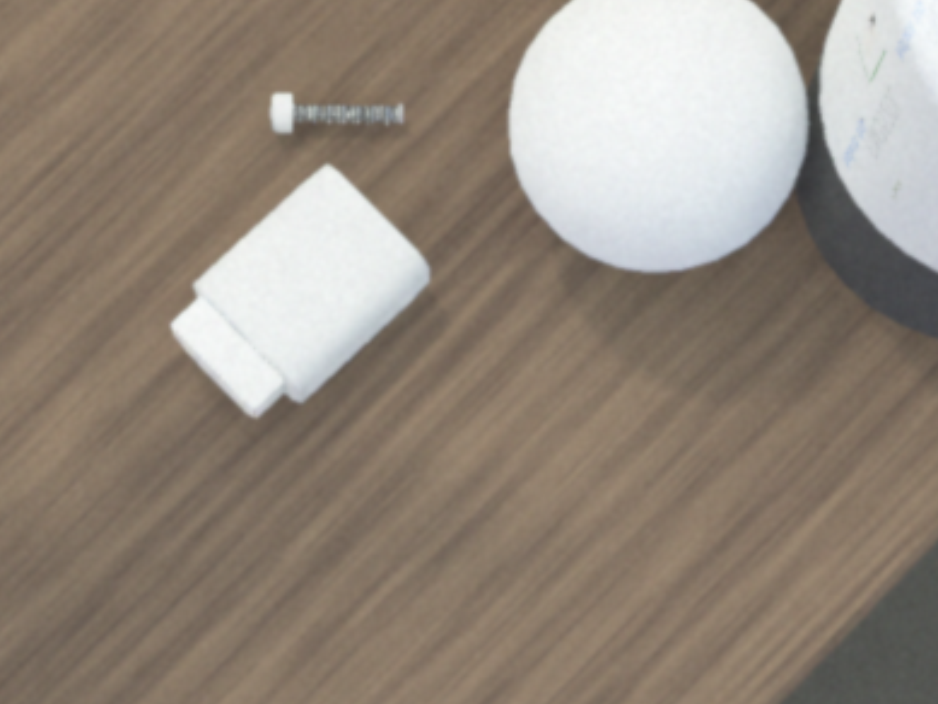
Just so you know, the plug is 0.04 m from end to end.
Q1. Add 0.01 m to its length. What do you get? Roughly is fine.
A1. 0.05 m

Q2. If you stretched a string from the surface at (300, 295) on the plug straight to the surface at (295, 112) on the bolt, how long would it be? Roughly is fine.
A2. Around 0.04 m

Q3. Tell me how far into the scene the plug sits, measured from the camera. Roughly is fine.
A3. Around 0.45 m

